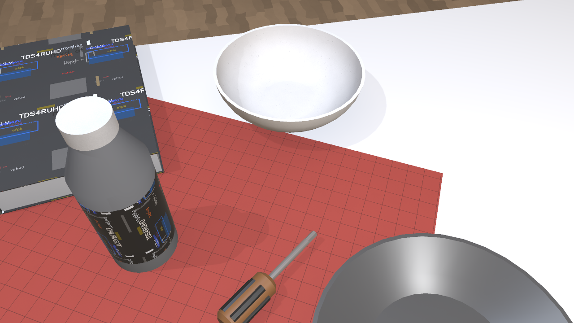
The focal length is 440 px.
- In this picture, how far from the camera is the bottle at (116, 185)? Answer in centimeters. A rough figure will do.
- 26 cm
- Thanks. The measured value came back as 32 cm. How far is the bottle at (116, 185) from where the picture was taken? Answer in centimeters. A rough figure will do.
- 32 cm
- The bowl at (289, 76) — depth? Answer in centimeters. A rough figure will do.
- 59 cm
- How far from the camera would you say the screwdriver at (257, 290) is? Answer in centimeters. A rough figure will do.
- 38 cm
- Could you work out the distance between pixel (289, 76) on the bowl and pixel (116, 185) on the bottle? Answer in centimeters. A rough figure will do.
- 33 cm
